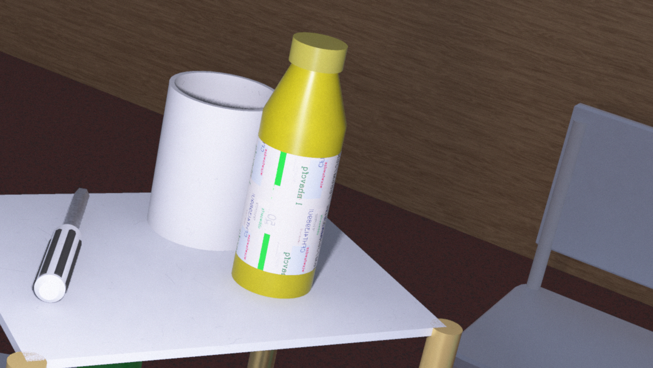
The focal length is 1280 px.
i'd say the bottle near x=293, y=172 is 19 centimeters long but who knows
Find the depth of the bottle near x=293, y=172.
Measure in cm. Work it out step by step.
Actual size ≈ 14.8 cm
Edges: (269, 296), (321, 34)
Size in the image = sqrt((321 - 269)^2 + (296 - 34)^2) = 267 px
Depth = focal length * actual size / size in the image = 1280 * 14.8 / 267 = 71.0 cm
